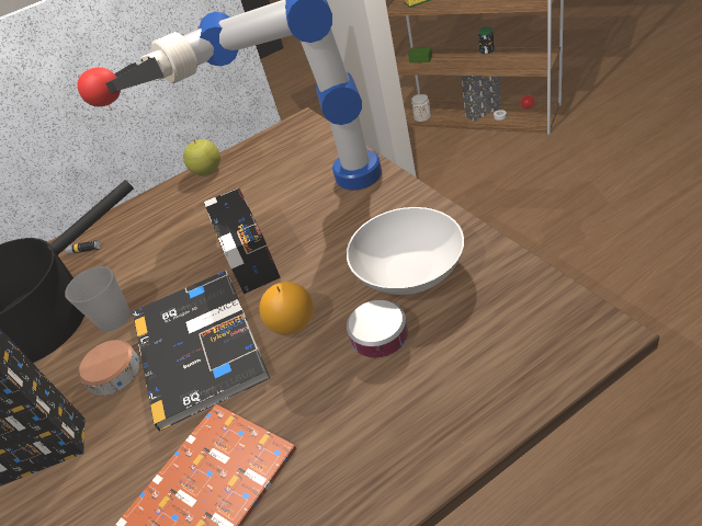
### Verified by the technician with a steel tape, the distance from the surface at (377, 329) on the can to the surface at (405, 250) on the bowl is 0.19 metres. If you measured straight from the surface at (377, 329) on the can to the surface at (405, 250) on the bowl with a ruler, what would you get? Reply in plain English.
Using the given value, 0.19 metres.

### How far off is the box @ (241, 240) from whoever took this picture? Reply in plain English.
Depth: 0.94 metres.

